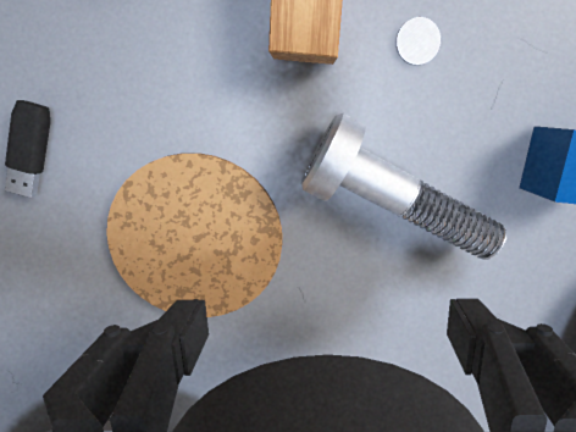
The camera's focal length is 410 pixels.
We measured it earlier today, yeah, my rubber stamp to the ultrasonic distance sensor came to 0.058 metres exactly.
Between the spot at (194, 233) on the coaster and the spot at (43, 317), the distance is 0.096 metres.
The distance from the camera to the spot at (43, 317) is 0.229 metres.
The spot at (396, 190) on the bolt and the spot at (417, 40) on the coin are 0.071 metres apart.
